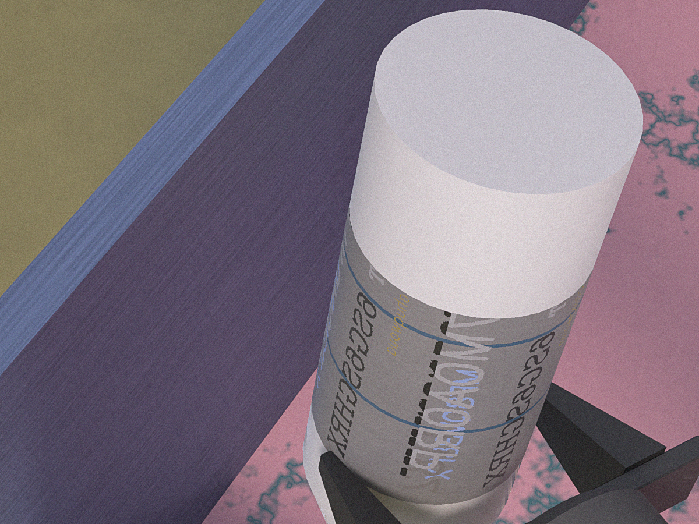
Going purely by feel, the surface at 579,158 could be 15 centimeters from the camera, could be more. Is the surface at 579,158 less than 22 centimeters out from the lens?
No.
